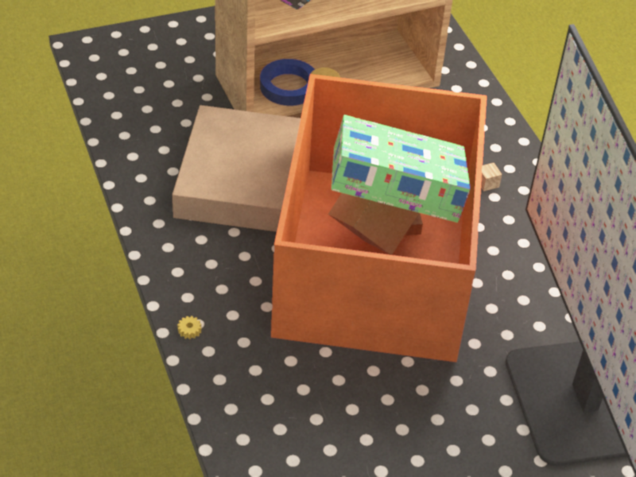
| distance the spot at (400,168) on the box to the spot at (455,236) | 0.32 m |
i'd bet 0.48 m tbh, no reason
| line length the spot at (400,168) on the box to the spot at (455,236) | 0.32 m |
